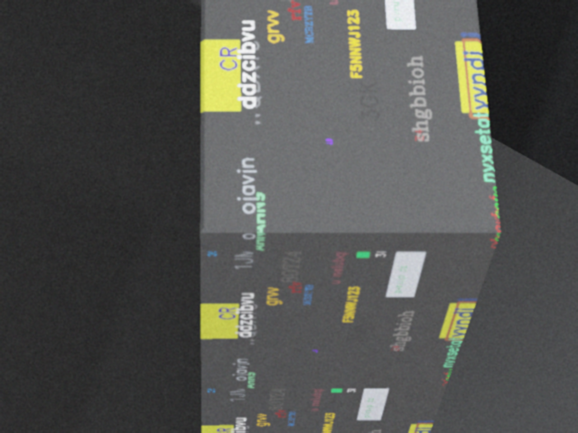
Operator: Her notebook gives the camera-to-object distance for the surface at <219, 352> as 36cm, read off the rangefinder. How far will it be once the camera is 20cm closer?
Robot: 16cm
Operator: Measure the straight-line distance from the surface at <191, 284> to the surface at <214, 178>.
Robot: 29.7cm
